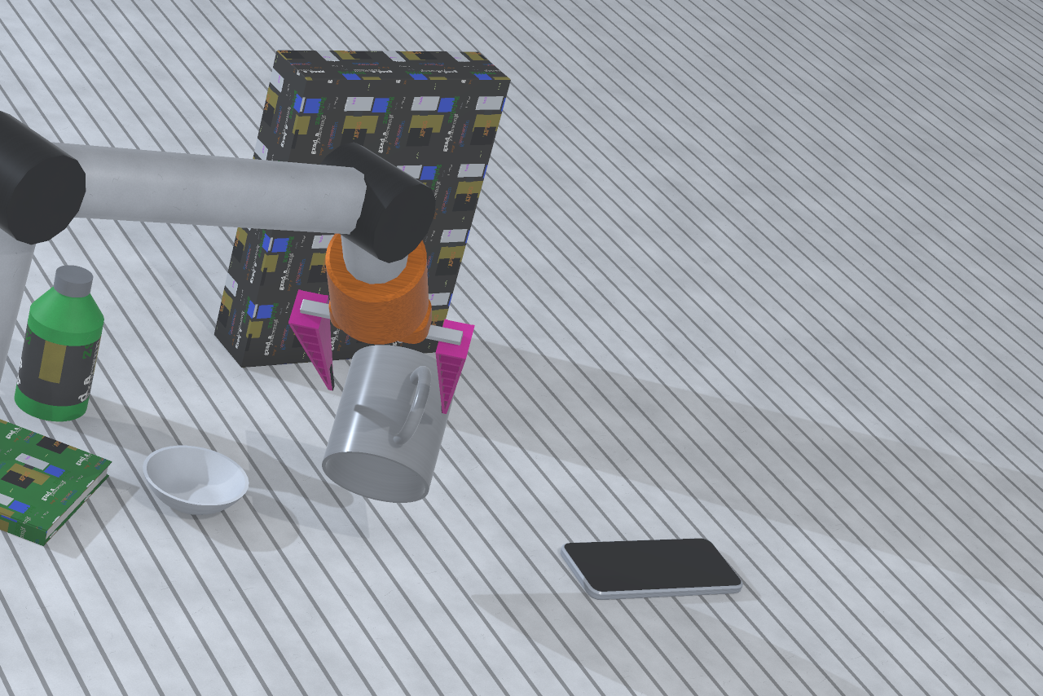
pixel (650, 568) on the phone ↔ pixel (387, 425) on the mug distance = 29 cm
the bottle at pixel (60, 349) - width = 6 cm
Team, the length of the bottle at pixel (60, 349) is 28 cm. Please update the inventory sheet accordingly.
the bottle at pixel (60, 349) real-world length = 28 cm
